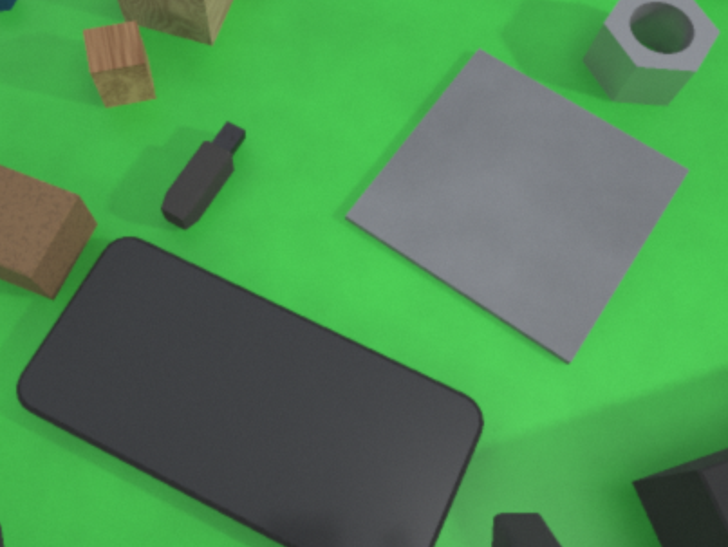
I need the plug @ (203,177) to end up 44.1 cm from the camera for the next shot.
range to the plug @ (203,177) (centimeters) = 22.9
